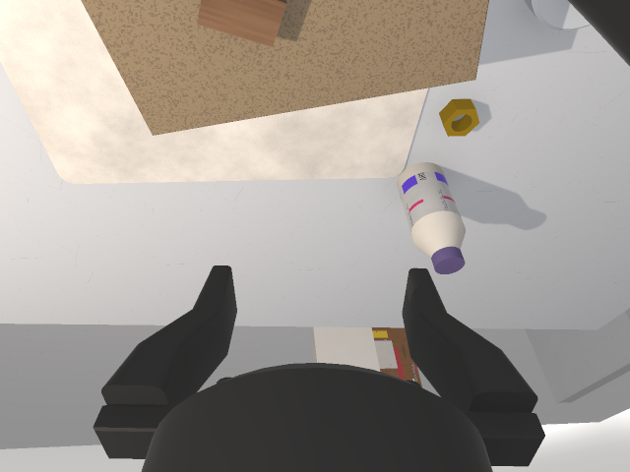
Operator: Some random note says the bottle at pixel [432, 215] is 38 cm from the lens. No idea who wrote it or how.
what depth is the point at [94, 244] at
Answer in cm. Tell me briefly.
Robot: Estimated at 55.5 cm.
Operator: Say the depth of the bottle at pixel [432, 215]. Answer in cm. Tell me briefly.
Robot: About 45.6 cm from the camera.
